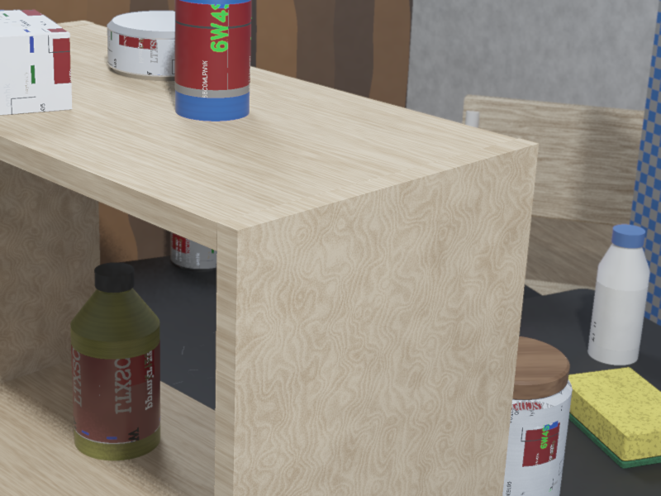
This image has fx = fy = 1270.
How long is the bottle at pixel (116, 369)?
The true length of the bottle at pixel (116, 369), not its pixel size, is 15.4 centimeters.
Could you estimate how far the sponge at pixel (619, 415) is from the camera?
The depth of the sponge at pixel (619, 415) is 105.8 centimeters.
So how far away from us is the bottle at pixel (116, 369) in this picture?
The distance between the lens and the bottle at pixel (116, 369) is 96.5 centimeters.
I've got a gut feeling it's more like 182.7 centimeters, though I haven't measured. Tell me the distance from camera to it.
Relative to the camera, the bottle at pixel (116, 369) sits at a depth of 96.5 centimeters.
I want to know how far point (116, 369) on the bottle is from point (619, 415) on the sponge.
Point (116, 369) on the bottle and point (619, 415) on the sponge are 41.6 centimeters apart.
